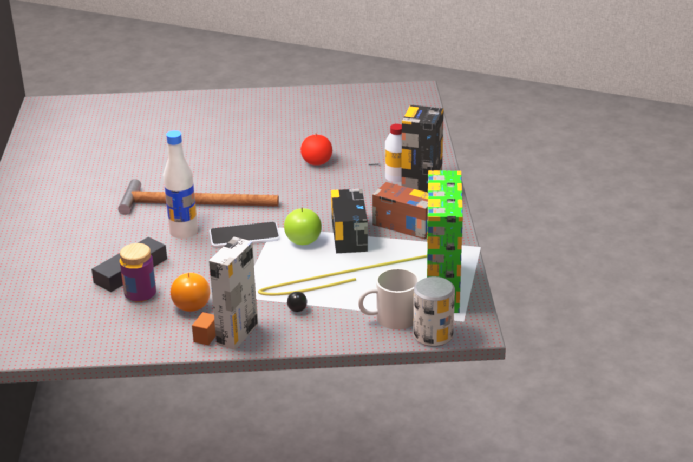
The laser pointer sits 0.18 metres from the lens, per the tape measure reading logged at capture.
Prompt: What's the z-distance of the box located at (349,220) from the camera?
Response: The box located at (349,220) has a depth from the camera of 2.55 metres.

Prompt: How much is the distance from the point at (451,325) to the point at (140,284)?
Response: From the point at (451,325) to the point at (140,284) it is 0.6 metres.

